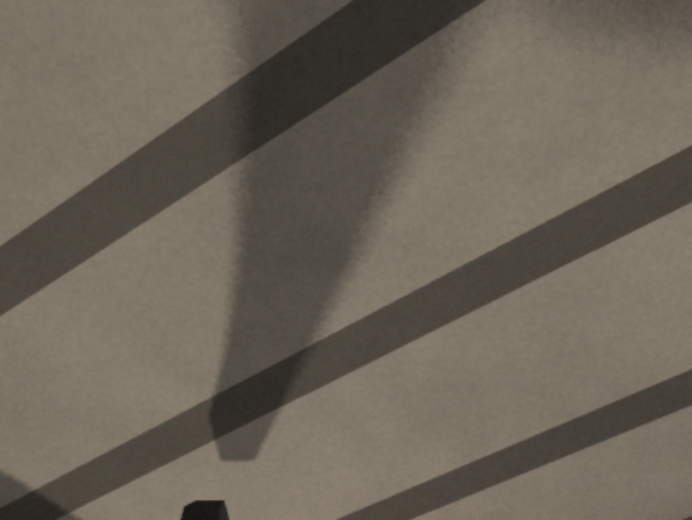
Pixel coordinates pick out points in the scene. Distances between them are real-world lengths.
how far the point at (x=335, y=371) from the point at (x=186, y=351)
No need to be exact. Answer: roughly 2 cm
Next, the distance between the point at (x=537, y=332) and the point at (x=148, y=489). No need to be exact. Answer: roughly 6 cm
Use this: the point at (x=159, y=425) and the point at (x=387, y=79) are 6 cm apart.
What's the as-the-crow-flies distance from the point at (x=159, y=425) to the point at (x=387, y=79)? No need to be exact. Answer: 6 cm
